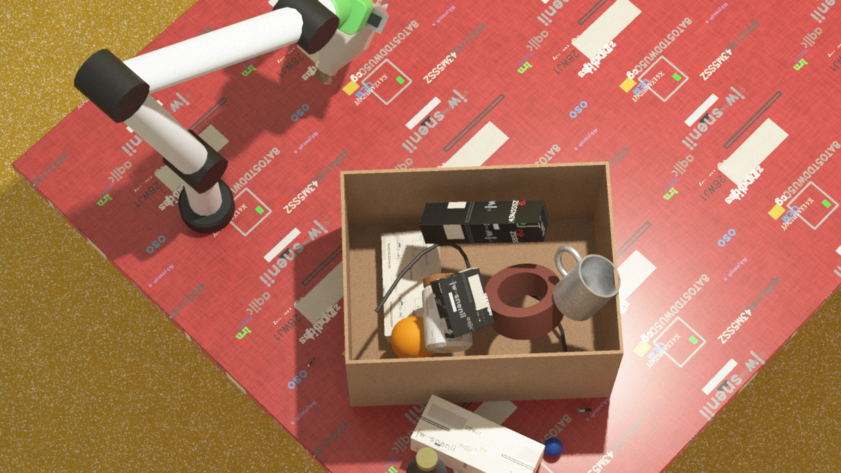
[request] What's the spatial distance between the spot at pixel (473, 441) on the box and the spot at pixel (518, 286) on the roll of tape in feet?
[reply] 0.8
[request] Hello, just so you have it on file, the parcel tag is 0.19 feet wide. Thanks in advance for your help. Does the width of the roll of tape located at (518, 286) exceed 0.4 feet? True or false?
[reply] False.
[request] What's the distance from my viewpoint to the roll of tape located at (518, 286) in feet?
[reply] 10
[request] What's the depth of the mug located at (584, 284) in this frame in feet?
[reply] 9.5
